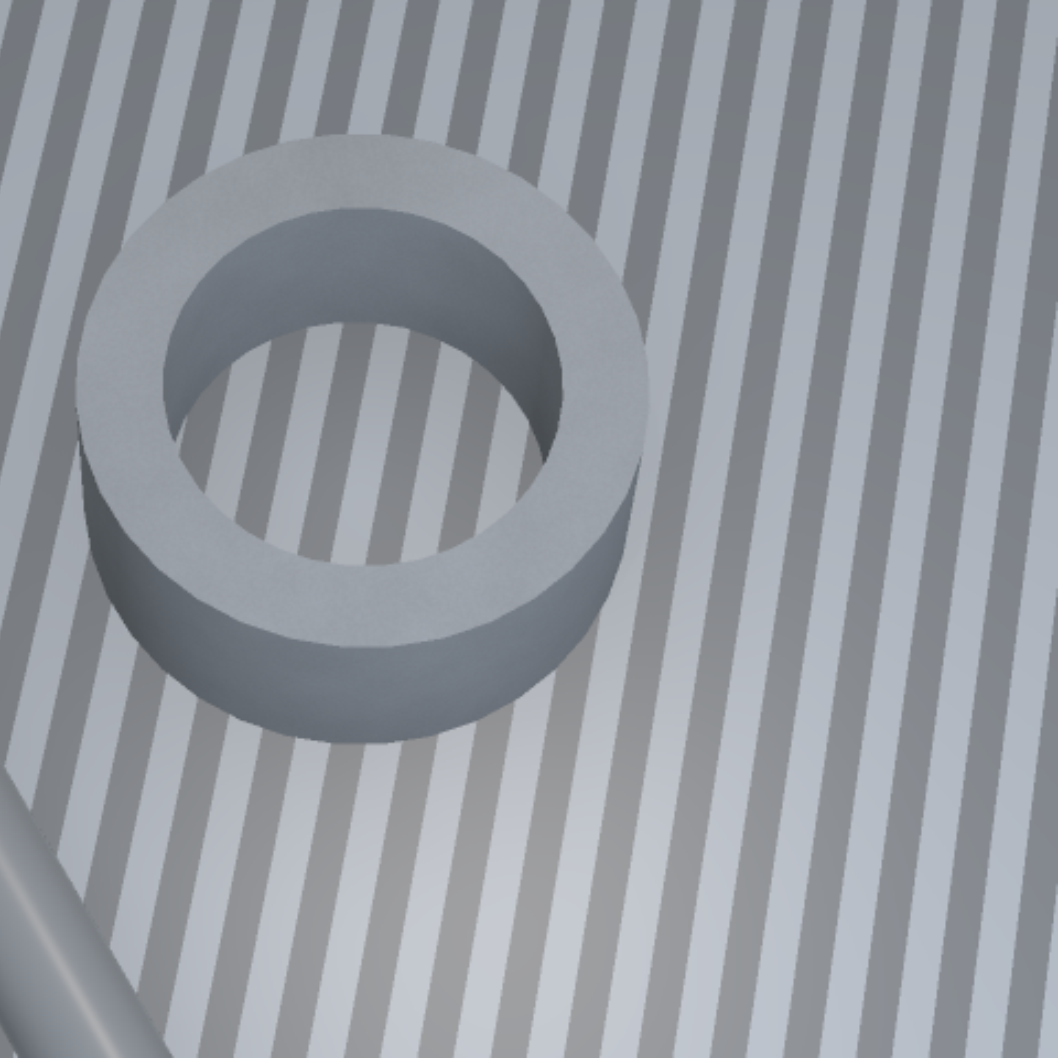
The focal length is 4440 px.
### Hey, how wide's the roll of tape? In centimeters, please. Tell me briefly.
10.6 centimeters

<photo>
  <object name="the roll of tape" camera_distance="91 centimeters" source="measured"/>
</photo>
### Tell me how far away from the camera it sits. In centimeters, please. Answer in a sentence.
That's 91 centimeters.

